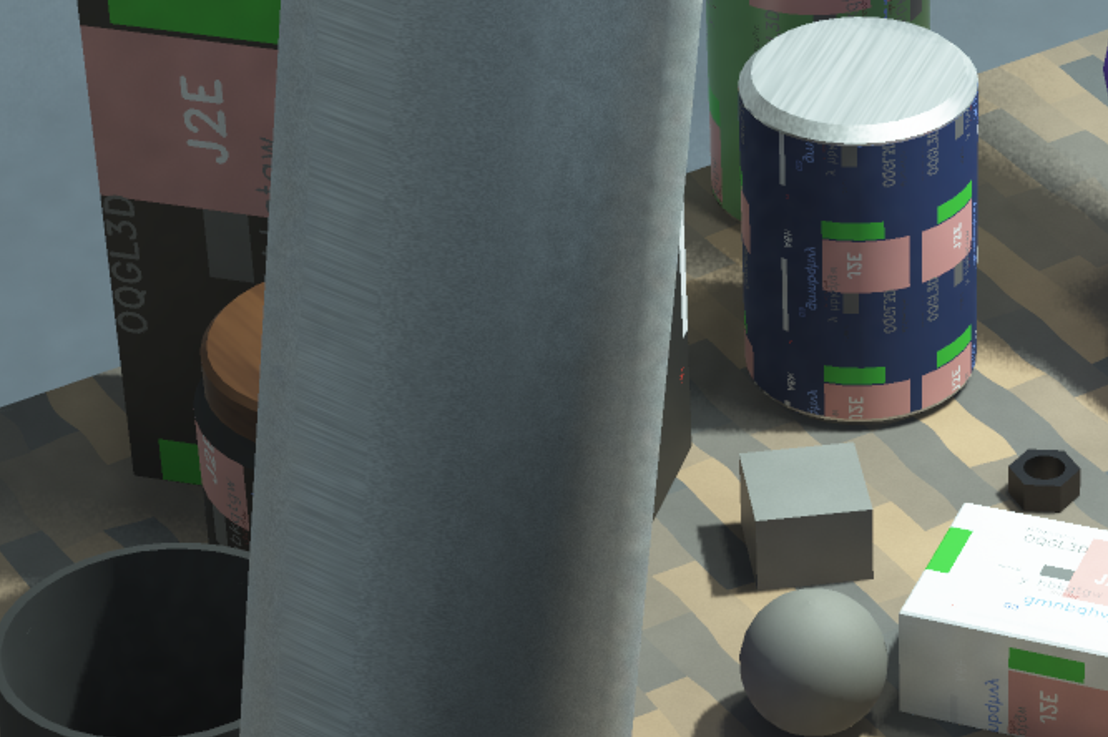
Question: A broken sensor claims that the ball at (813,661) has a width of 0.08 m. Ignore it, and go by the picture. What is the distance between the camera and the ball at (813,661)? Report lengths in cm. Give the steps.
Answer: Actual size ≈ 4.2 cm
Opposite edges: (740, 662), (886, 662)
Size in the image = 886 - 740 = 146 px
Focal length ≈ 4830 px
Depth = focal length × actual size / size in the image = 4830 × 4.2 / 146 = 138.9 cm
